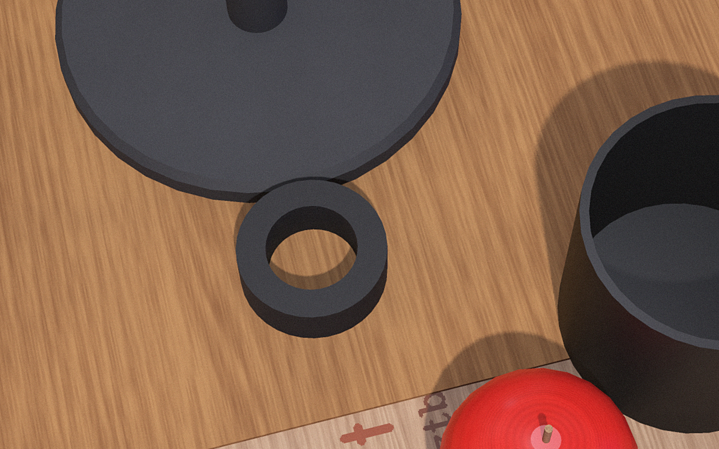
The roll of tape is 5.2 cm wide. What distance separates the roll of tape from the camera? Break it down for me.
Real size ~ 5.2 cm (given)
Endpoints: (237, 266), (387, 251)
Size in the image = sqrt((387 - 237)**2 + (266 - 251)**2) = 151 px
Focal length ~ 1700 px
Depth = focal length * real size / size in the image = 1700 * 5.2 / 151 = 58.5 cm
